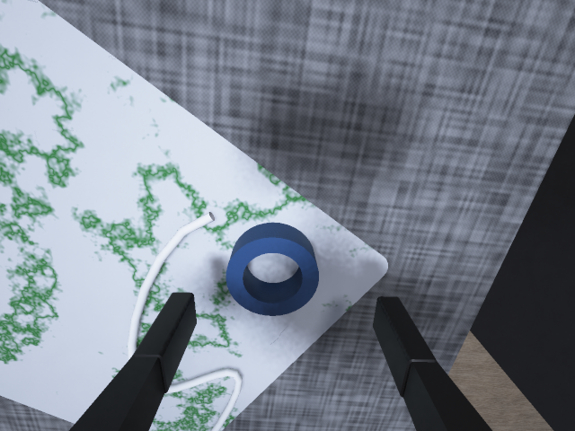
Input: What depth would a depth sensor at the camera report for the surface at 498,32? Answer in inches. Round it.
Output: 5 inches.
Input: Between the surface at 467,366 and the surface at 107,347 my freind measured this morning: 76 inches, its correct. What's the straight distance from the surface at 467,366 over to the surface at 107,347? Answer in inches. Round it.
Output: It comes to 76 inches.
